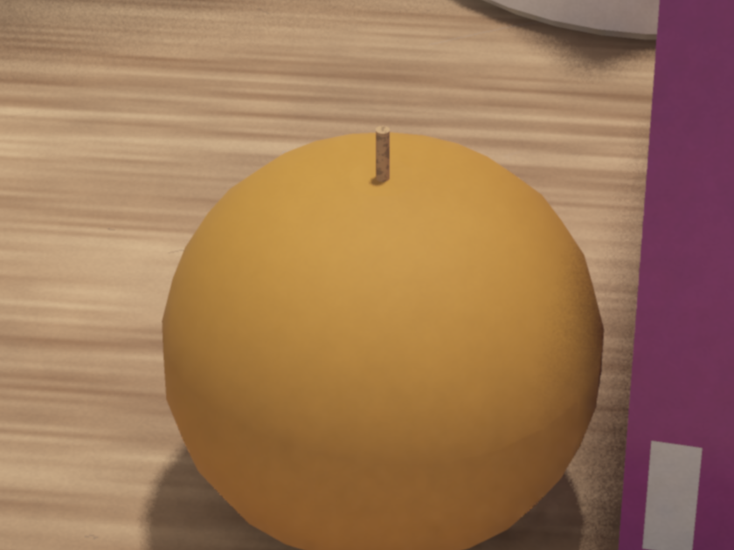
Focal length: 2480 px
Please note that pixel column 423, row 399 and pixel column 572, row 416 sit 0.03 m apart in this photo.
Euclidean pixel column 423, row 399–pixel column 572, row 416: 0.03 m.
